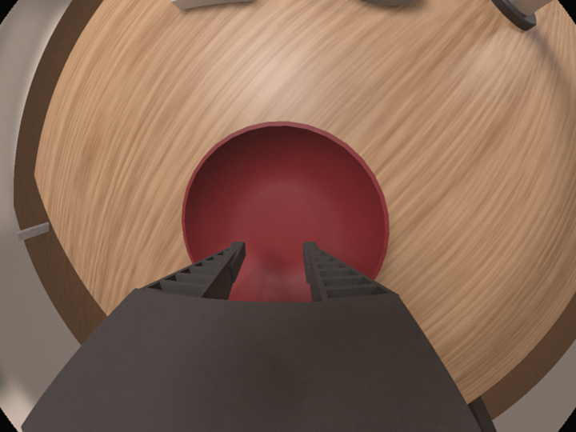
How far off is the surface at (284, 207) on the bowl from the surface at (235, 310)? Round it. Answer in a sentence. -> The direct distance between the surface at (284, 207) on the bowl and the surface at (235, 310) works out to 12 centimeters.
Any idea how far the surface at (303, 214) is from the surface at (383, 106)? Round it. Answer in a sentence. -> The Euclidean distance from the surface at (303, 214) to the surface at (383, 106) measures 11 centimeters.
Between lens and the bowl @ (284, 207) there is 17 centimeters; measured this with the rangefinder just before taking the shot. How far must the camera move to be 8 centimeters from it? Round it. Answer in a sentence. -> That comes to 9 centimeters.
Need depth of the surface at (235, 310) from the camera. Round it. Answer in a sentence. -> The surface at (235, 310) sits 5 centimeters from the camera.
